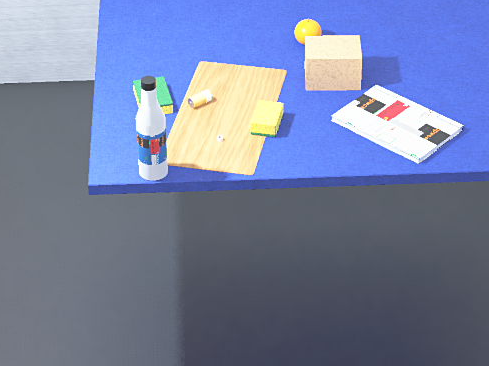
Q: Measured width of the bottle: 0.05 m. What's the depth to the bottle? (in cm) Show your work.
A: Actual size ≈ 5.0 cm (your figure)
Opposite edges: (136, 128), (165, 127)
Size in pixels = √((165 − 136)² + (128 − 127)²) = 29 px
Focal length ≈ 1430 px
Distance = focal length × actual size ÷ size in pixels = 1430 × 5.0 ÷ 29 = 246.6 cm
